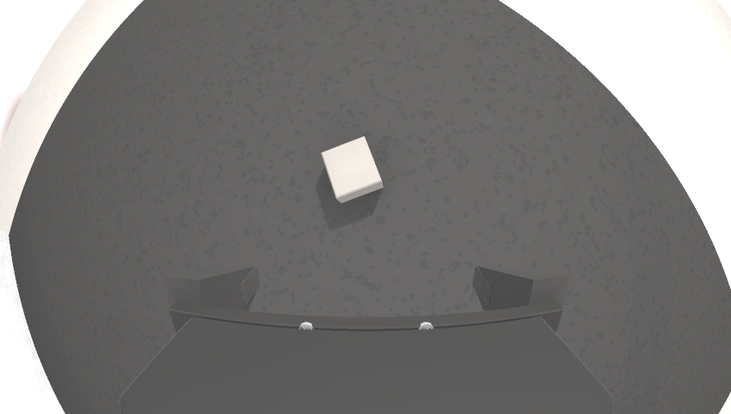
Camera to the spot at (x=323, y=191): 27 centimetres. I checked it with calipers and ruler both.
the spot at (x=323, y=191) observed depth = 27 centimetres
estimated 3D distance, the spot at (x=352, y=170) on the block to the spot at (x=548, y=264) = 20 centimetres
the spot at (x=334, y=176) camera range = 24 centimetres
